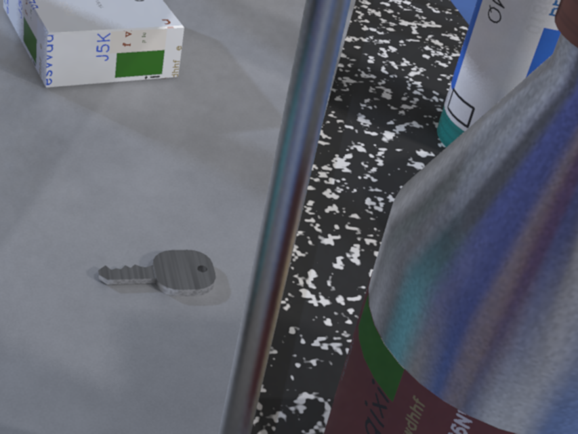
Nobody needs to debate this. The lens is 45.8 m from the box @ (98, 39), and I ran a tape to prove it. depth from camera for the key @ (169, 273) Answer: approximately 36.5 cm
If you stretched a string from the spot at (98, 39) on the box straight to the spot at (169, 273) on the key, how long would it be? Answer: approximately 14.9 cm
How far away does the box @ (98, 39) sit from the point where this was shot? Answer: It looks closer to 45.8 cm, so I'd double-check that 45.8 m.
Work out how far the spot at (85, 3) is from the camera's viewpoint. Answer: approximately 47.5 cm
